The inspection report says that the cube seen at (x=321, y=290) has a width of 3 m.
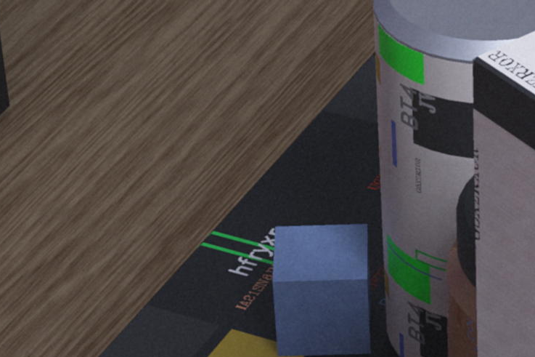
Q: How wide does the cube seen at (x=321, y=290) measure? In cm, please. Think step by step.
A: 3 m can't be right, so I'll go by the picture.
Distance from the camera ~ 83.6 cm
Opposite edges: (274, 291), (369, 288)
Size in pixels = sqrt((369 - 274)**2 + (291 - 288)**2) = 95 px
Focal length ~ 2810 px
True size = distance from the camera * size in pixels / focal length = 83.6 * 95 / 2810 = 2.8 cm
